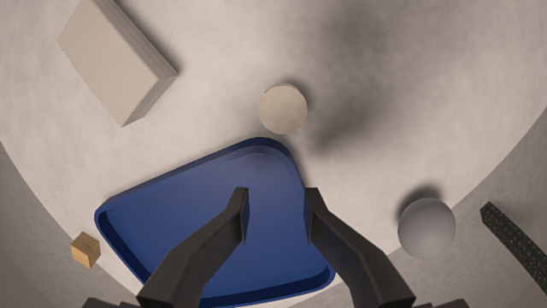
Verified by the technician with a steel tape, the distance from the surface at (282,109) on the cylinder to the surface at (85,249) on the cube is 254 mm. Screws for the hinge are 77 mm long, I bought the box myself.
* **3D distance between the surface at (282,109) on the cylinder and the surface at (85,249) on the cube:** 254 mm
